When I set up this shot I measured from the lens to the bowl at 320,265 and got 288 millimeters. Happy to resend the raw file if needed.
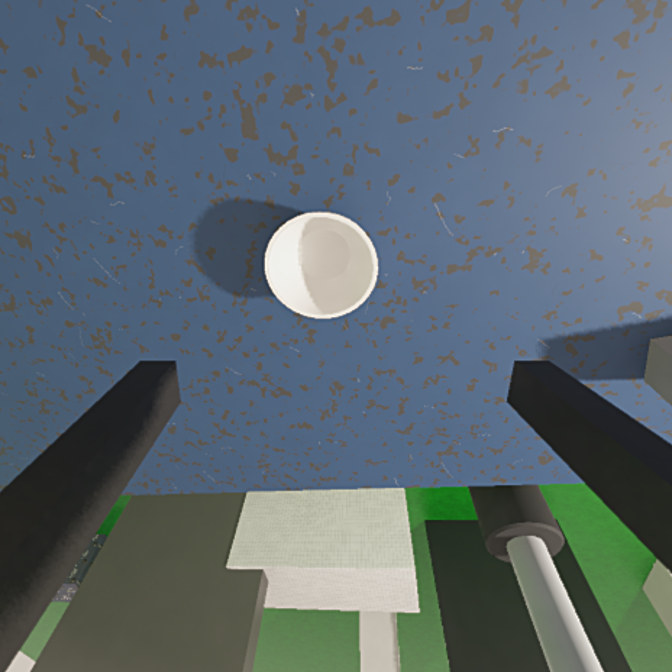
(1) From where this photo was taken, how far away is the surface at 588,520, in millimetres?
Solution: 1967
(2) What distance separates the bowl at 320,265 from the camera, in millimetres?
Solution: 288
